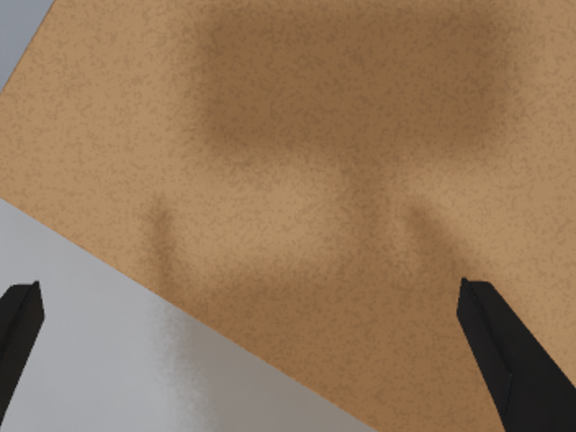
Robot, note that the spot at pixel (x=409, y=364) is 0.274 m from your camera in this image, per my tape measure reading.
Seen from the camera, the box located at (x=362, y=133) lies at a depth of 0.256 m.
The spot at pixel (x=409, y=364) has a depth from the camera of 0.274 m.
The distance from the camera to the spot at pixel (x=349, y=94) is 0.254 m.
